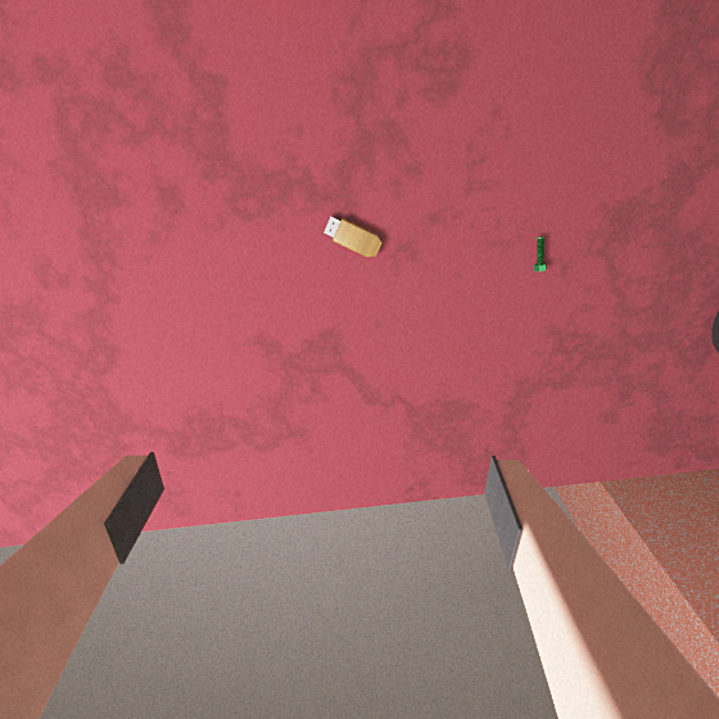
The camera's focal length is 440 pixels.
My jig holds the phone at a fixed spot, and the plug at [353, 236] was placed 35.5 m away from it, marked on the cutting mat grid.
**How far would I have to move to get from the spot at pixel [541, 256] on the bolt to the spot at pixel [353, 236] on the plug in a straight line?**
Around 15.7 cm

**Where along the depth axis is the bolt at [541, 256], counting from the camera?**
Around 36.5 cm

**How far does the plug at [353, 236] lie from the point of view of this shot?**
Roughly 35.5 cm. The 35.5 m figure must have the wrong number or unit.

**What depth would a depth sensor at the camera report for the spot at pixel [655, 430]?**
Around 45 cm

